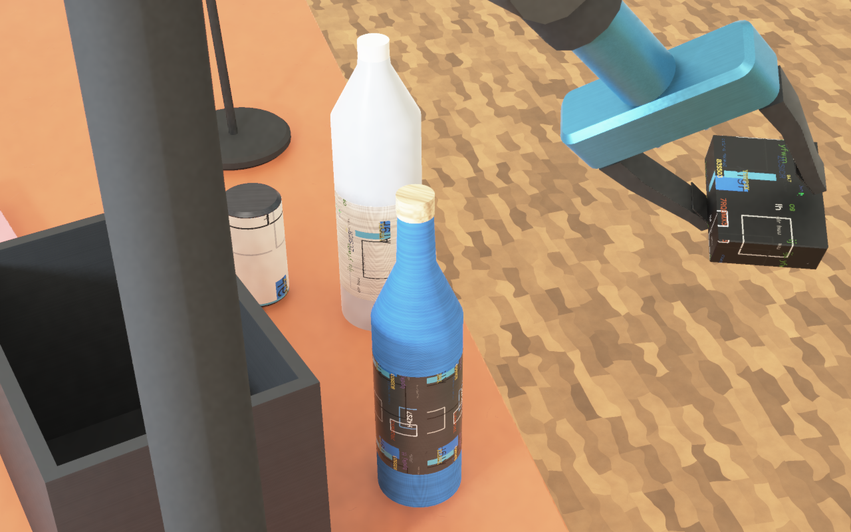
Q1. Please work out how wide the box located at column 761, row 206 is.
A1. The span of the box located at column 761, row 206 from edge to edge is 79 mm.

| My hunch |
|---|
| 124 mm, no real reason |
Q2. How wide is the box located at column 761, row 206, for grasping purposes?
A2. The true width of the box located at column 761, row 206 is 79 mm.

